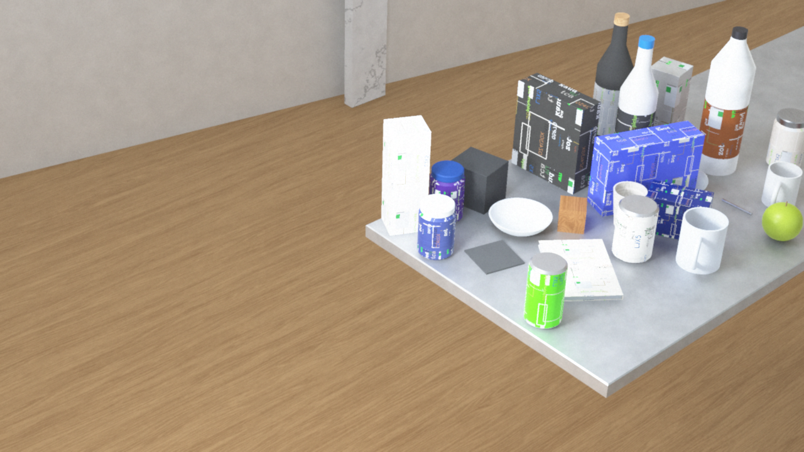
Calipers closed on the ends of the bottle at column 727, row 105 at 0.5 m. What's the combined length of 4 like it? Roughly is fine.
2 m
